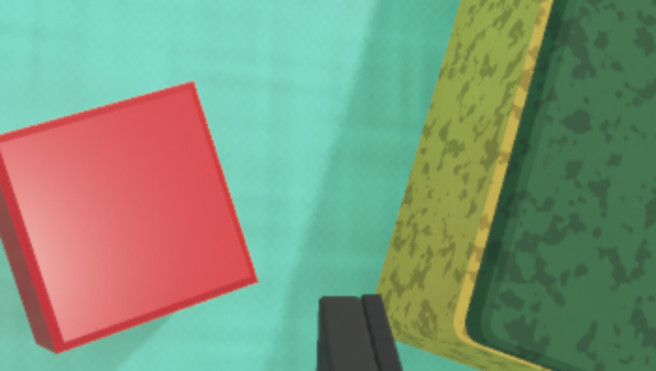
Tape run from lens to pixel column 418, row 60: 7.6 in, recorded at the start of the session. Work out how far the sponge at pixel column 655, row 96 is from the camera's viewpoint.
about 6.3 in
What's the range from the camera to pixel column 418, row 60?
7.6 in
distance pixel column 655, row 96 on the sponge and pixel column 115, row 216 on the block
about 3.5 in
